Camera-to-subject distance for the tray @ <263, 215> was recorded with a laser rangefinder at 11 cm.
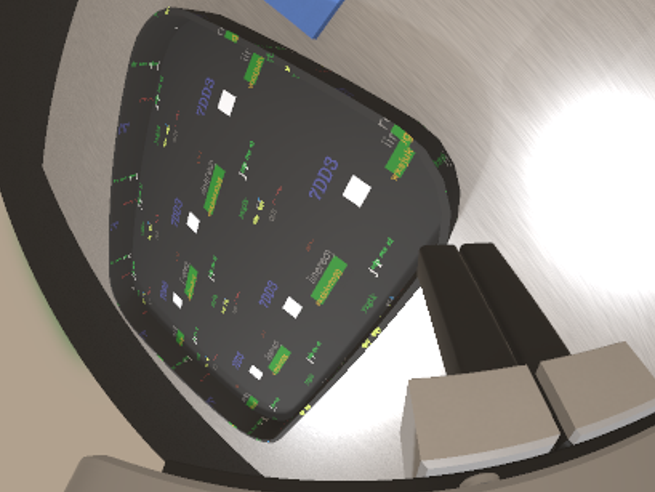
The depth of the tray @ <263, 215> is 11 cm.
